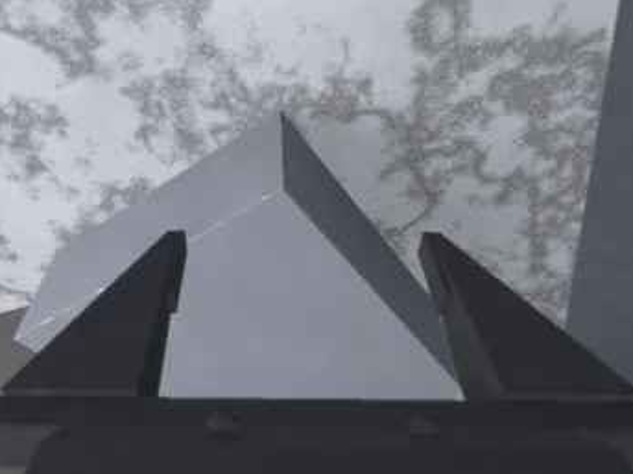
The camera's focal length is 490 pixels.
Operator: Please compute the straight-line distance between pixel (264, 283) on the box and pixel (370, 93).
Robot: ~9.9 cm
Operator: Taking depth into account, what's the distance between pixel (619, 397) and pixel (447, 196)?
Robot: ~18.1 cm
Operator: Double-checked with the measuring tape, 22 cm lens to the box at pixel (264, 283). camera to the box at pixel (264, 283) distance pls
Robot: 22 cm
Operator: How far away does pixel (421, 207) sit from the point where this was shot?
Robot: ~27.9 cm
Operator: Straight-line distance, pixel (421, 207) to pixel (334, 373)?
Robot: ~10.1 cm
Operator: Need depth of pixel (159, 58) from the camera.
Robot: ~20.5 cm
